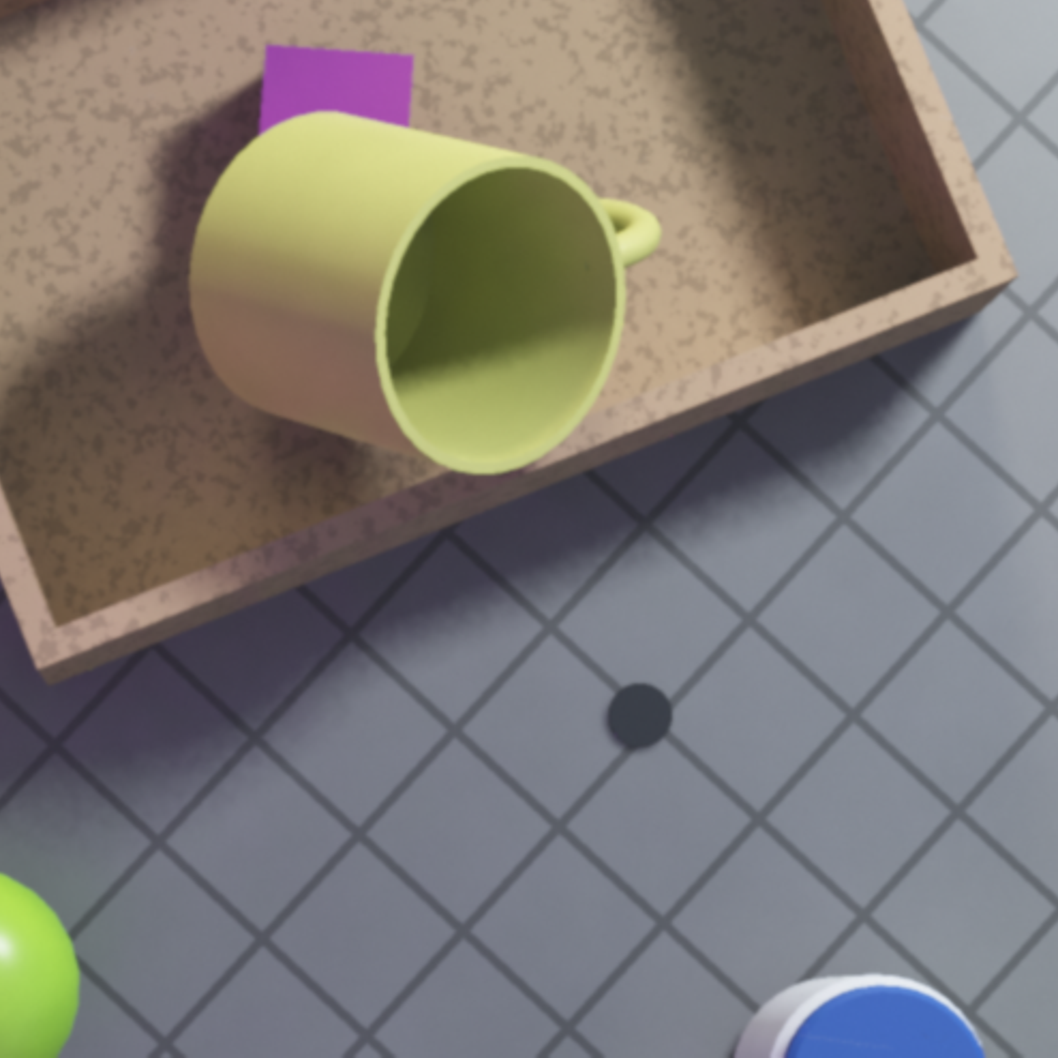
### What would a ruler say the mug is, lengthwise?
I make the mug about 0.12 metres.

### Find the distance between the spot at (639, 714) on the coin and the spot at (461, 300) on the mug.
Just about 0.14 metres.

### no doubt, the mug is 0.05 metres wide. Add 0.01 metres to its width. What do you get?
Going by the figure you gave, it's 0.06 metres.

